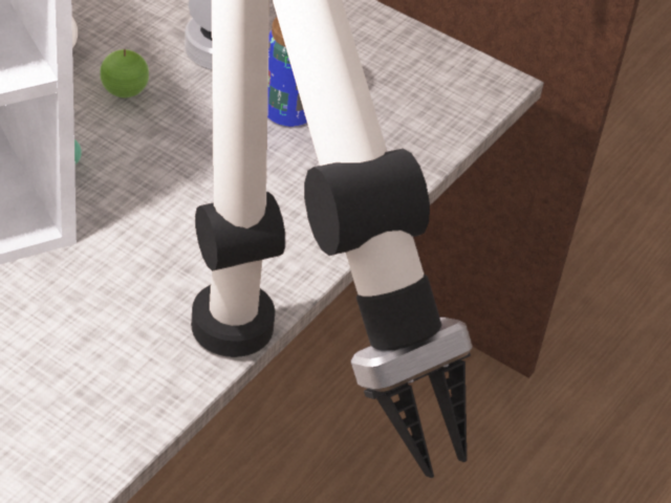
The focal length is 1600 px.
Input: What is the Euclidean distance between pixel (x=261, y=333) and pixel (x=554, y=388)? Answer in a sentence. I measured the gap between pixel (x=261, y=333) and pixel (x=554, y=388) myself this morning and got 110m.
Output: Roughly 1.28m. The 110m figure must have the wrong number or unit.
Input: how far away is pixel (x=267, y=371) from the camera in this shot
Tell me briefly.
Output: 2.92m from the camera.
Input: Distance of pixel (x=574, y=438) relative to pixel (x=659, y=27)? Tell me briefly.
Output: Somewhere around 1.32m.
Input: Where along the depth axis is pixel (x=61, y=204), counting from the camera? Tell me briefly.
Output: Around 1.85m.
